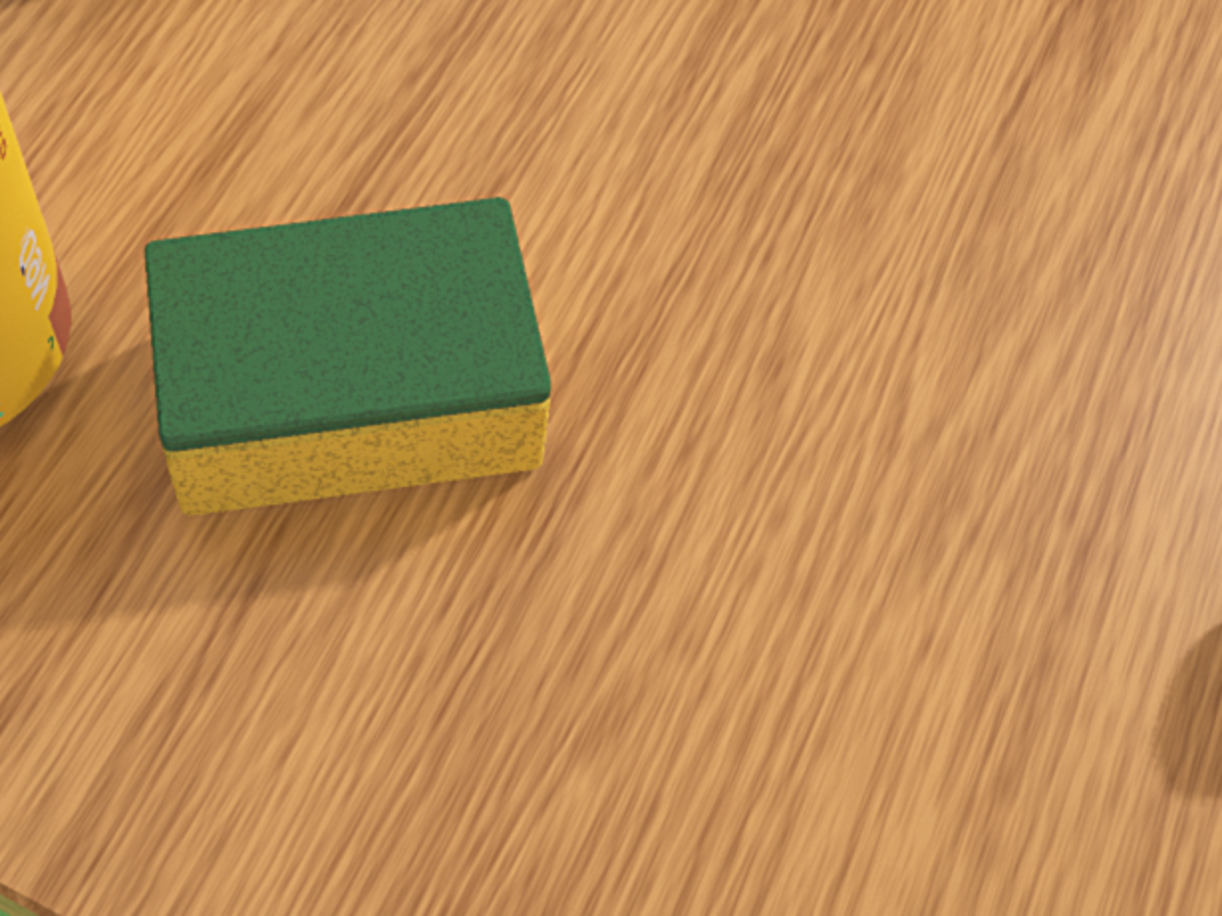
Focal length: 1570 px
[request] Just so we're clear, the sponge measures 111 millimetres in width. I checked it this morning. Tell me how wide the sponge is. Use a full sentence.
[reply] Width-wise, the sponge comes in at 111 millimetres.
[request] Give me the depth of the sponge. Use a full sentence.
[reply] The sponge is at a depth of 448 millimetres.
